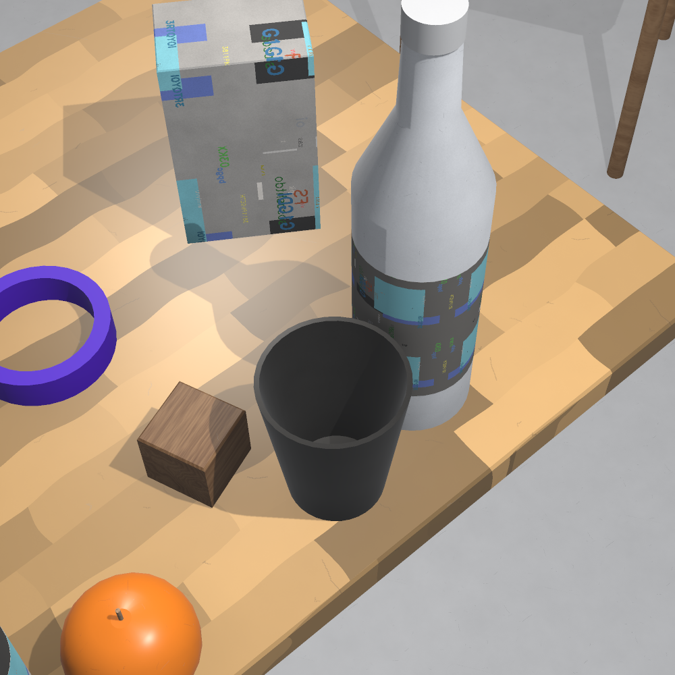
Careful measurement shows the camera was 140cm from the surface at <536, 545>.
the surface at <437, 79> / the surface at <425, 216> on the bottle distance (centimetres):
7
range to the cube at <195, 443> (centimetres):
60
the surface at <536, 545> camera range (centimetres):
140
